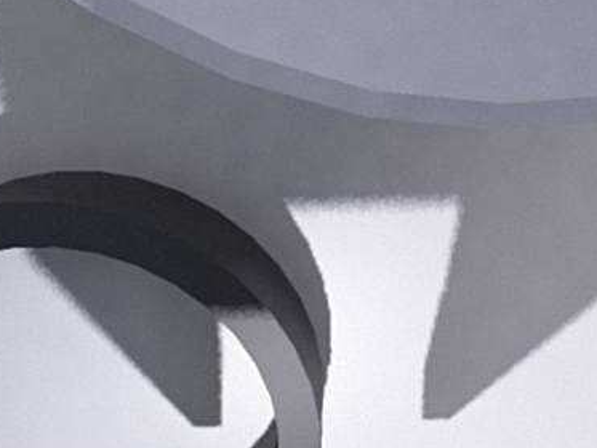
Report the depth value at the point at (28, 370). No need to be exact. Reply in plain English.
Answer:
Estimated at 16 cm.
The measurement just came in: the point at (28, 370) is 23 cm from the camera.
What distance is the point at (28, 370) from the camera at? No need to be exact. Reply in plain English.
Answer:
Using the given value, 23 cm.
